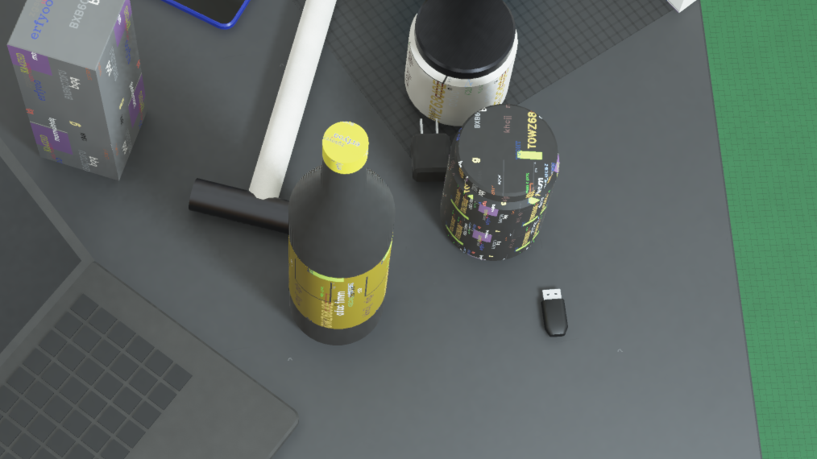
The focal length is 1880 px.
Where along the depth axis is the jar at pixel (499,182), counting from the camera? 140 cm
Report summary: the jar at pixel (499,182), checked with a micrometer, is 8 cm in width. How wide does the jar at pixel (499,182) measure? 8 cm
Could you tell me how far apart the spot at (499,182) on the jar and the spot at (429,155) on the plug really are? 13 cm
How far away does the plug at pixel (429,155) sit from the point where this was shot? 152 cm
